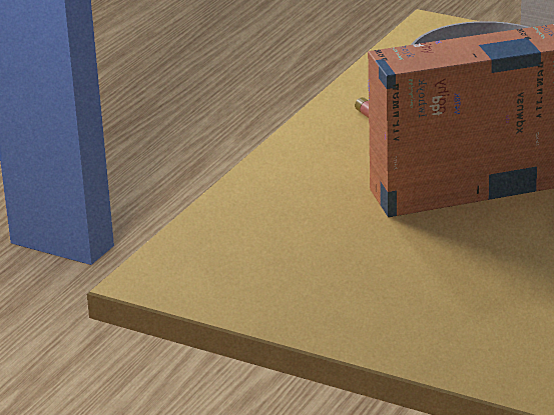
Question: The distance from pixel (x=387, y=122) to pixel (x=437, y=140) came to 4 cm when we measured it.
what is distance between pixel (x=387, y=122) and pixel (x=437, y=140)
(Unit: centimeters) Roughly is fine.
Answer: 4 cm

